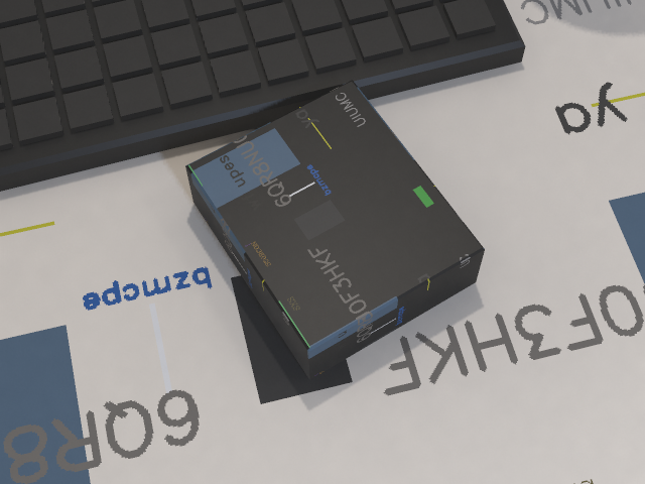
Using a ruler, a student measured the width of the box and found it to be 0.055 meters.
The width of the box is 0.055 meters.
